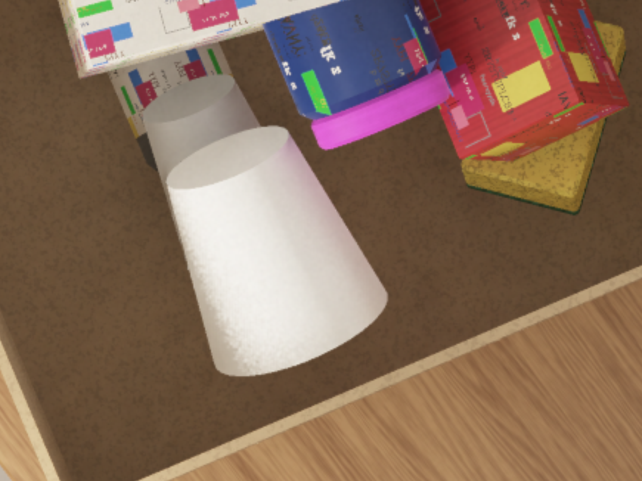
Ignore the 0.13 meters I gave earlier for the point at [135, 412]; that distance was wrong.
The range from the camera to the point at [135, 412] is 2.52 meters.
